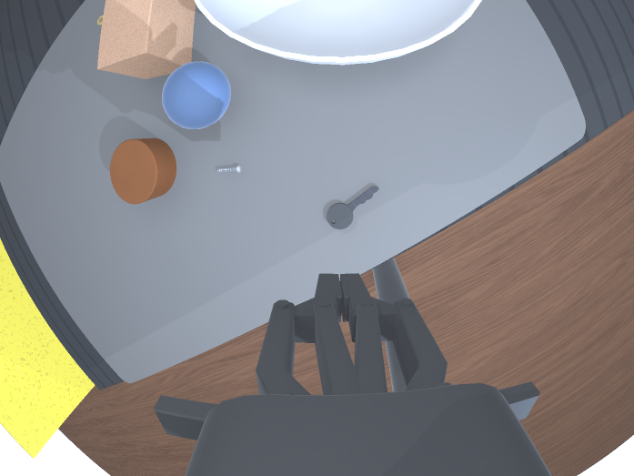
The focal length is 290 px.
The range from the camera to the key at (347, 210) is 8.7 inches.
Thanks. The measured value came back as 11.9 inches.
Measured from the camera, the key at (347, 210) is 11.9 inches away.
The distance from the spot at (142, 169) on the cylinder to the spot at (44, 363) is 28.3 inches.
